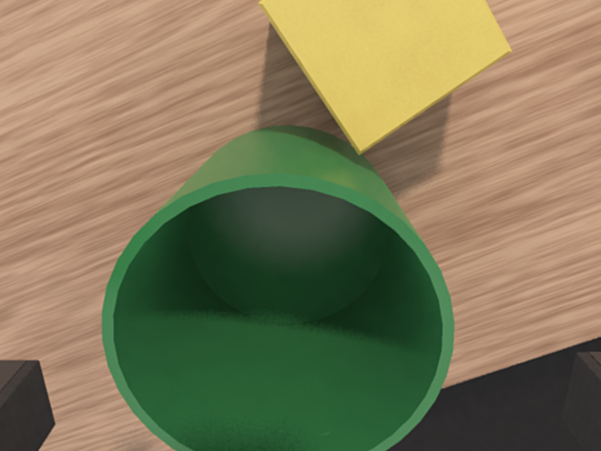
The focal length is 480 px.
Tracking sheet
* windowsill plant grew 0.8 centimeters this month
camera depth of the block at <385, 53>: 13.4 centimeters
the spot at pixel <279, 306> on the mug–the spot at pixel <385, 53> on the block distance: 12 centimeters
